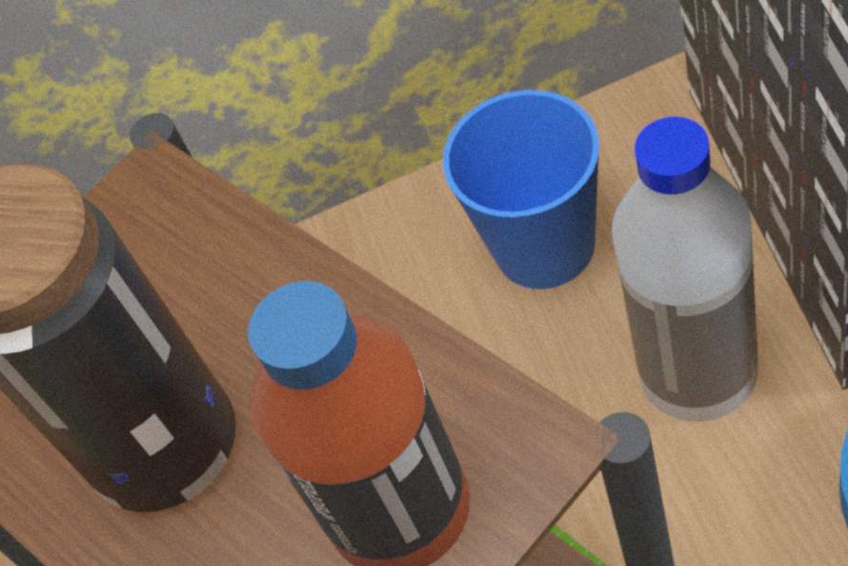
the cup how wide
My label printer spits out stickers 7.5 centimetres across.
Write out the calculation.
Depth ≈ 74.4 cm
Endpoints: (449, 186), (596, 192)
Span in the image = √((596 − 449)² + (192 − 186)²) = 147 px
Focal length ≈ 1480 px
Real span = depth × span in the image / focal length = 74.4 × 147 / 1480 = 7.4 cm
